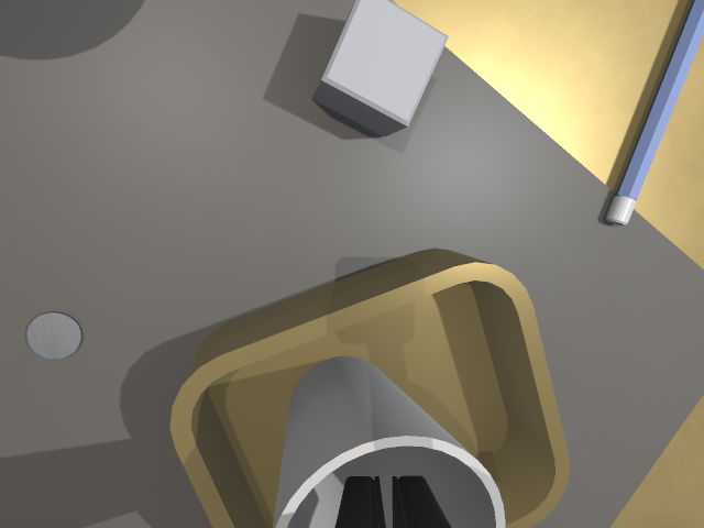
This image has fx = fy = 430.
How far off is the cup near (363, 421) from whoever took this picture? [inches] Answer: The depth is 5.1 inches.
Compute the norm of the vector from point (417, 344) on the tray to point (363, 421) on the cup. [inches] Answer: It's about 3.3 inches.
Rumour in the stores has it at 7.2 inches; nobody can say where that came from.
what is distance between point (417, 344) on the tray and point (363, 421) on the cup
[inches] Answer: Close to 3.3 inches.
